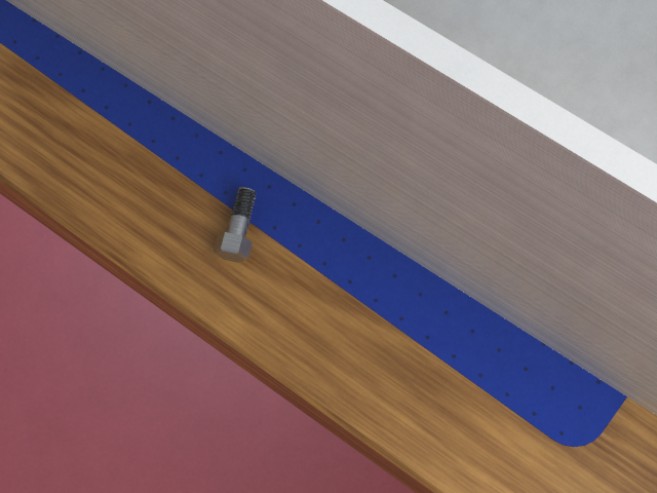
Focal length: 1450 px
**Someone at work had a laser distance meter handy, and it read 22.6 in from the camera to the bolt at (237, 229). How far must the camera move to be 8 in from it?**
14.6 in

